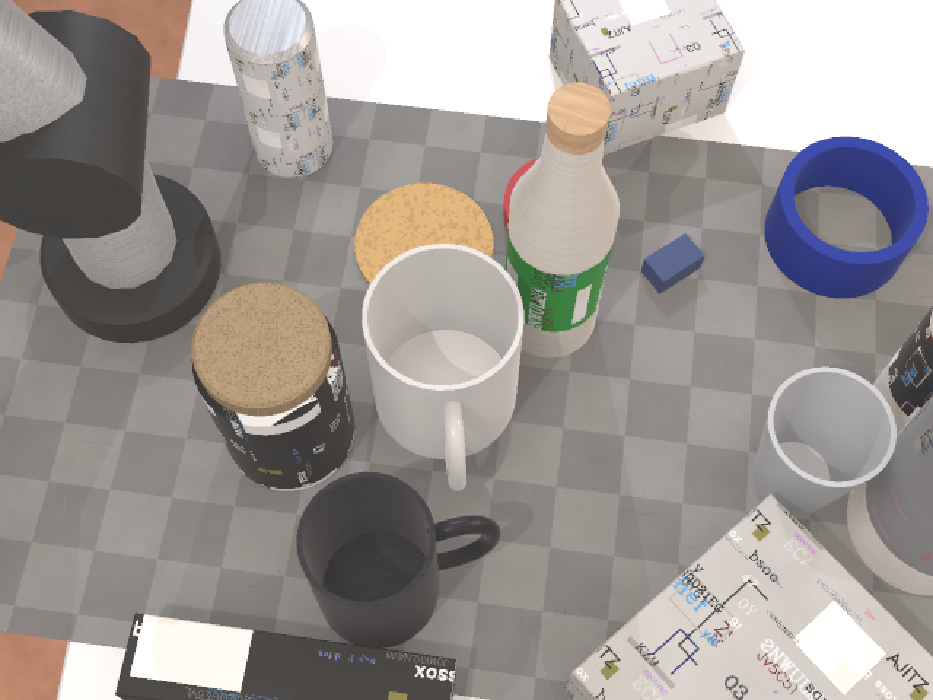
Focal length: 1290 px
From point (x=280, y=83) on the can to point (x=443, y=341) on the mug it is 18.7cm.
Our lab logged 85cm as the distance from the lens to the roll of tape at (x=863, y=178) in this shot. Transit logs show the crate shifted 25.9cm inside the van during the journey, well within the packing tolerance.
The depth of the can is 76.8cm.
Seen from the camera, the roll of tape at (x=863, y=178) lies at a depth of 85cm.
